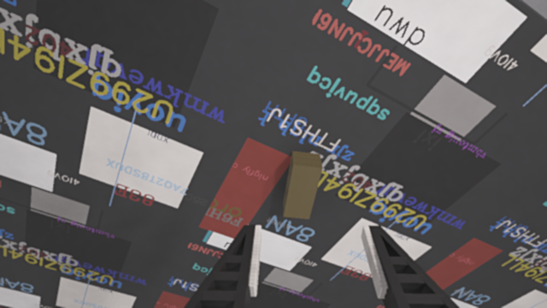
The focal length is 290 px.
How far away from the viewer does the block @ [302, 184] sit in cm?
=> 35.2
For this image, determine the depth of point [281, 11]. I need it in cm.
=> 27.1
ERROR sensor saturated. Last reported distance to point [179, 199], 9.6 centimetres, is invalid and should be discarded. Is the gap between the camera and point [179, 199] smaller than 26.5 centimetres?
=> No.
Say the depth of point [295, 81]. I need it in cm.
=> 30.9
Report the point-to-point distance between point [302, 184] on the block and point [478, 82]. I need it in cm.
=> 21.6
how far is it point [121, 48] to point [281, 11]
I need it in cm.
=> 16.3
